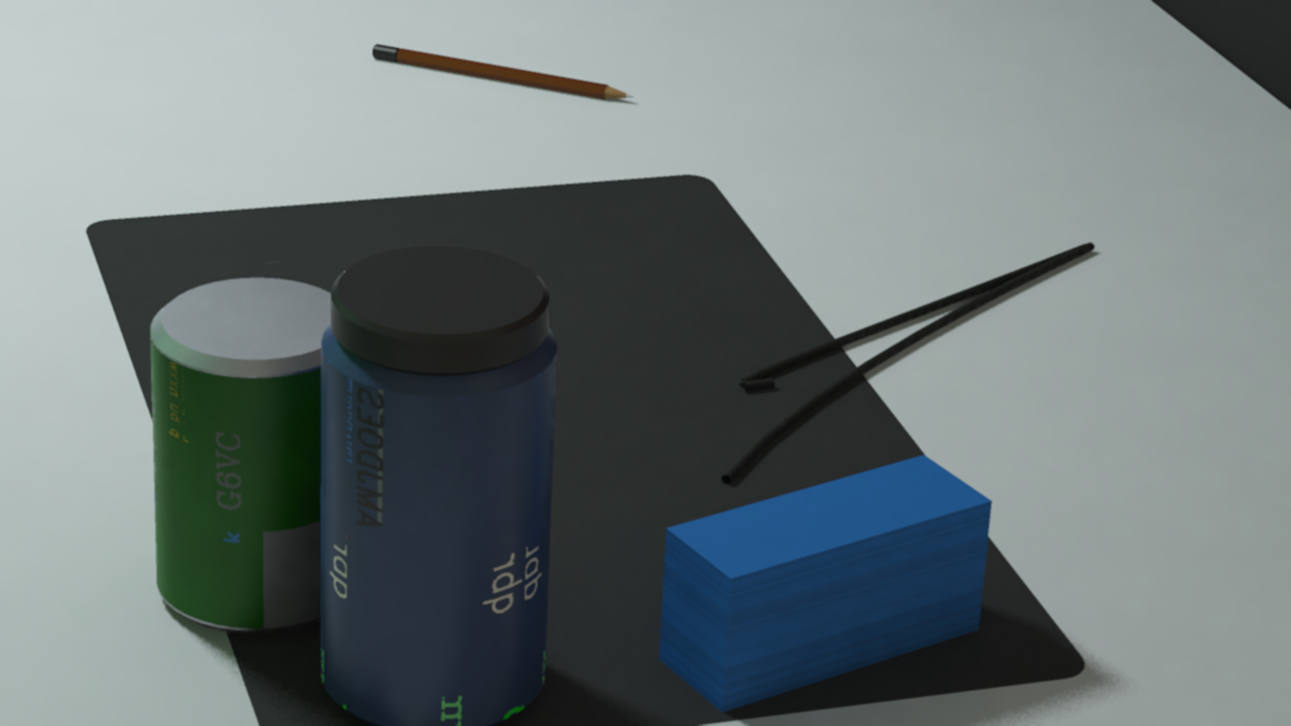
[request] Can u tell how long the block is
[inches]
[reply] Approximately 4.9 in
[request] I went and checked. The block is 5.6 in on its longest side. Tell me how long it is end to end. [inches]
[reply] 5.6 in
